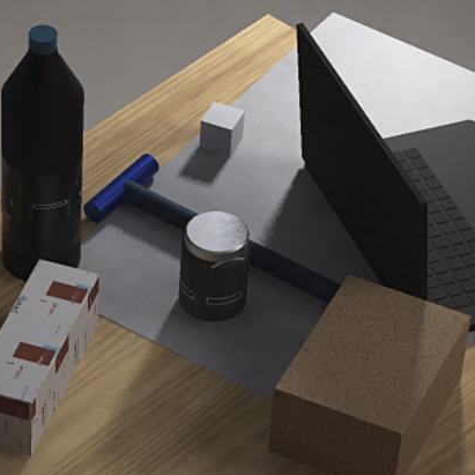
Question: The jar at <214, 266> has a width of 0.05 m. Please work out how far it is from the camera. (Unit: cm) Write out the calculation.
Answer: True span = 5.0 cm (from the question)
Edge pixels: (181, 263), (248, 269)
Span in pixels = √((248 - 181)² + (269 - 263)²) = 67 px
Focal length ≈ 2600 px
Distance from the camera = focal length · true span / span in pixels = 2600 · 5.0 / 67 = 194.0 cm
